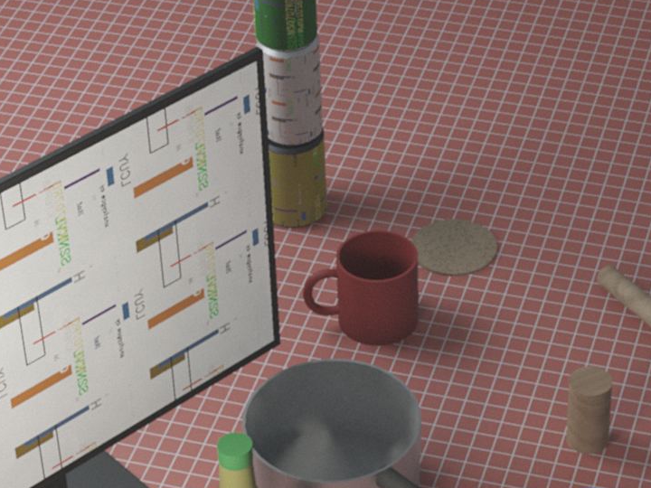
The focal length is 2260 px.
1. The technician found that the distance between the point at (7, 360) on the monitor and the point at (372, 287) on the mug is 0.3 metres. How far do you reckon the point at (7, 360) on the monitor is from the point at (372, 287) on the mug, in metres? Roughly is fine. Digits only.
0.3
